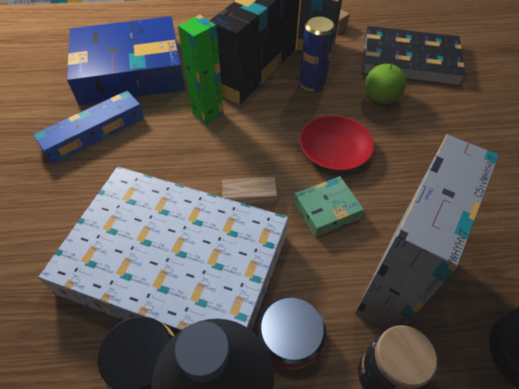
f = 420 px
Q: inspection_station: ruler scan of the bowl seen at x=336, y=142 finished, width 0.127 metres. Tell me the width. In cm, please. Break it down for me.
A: Physical size = 12.7 cm (given)
So the width is 12.7 cm.
